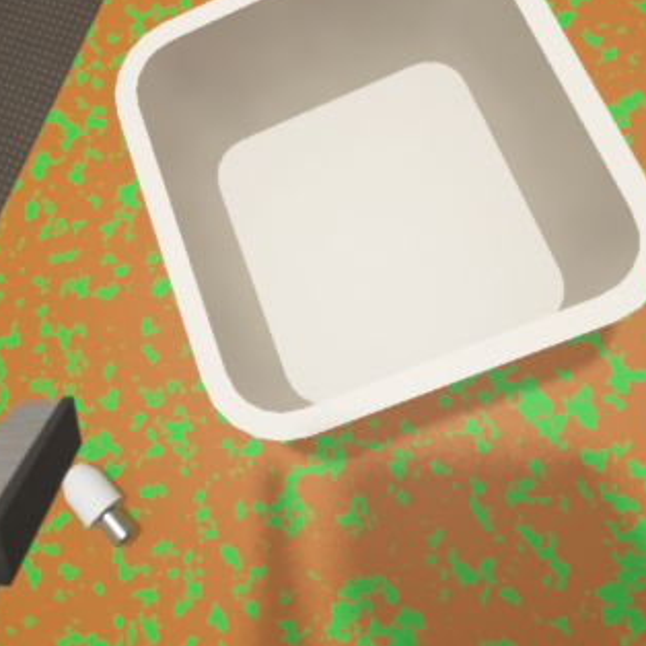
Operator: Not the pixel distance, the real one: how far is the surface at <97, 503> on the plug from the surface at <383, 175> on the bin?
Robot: Roughly 17.5 centimeters in a straight line.
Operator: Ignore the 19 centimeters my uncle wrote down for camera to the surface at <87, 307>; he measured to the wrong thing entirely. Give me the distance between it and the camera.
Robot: The surface at <87, 307> sits about 27.4 centimeters away.
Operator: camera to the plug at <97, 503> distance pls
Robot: I'd estimate 24.7 centimeters.
